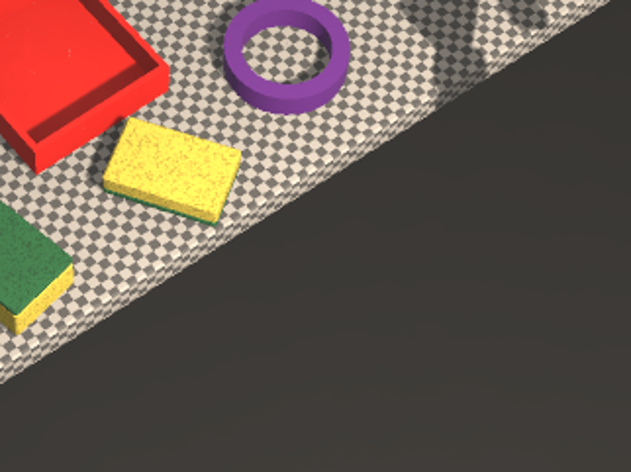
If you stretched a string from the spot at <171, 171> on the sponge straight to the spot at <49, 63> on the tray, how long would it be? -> ~0.5 ft
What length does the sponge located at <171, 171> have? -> 0.3 ft end to end.
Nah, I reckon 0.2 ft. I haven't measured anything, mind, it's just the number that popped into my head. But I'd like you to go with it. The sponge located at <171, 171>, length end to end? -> It's 0.3 ft long.
